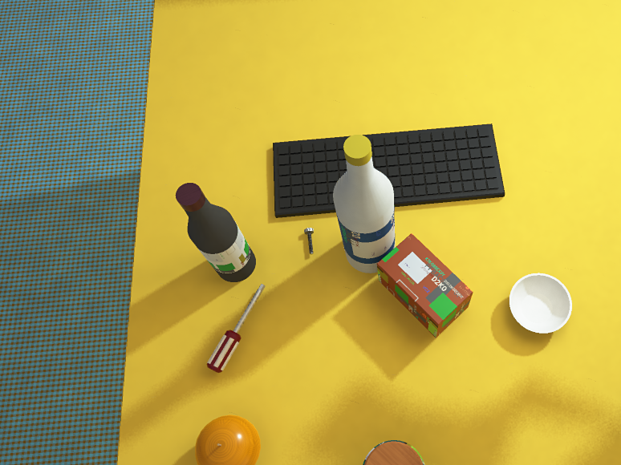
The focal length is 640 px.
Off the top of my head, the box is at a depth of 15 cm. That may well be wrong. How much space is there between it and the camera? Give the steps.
Actual size ≈ 12.8 cm
Endpoints: (391, 251), (457, 317)
Apparent size = √((457 − 391)² + (317 − 251)²) = 93 px
Depth = focal length × actual size ÷ apparent size = 640 × 12.8 ÷ 93 = 88.1 cm
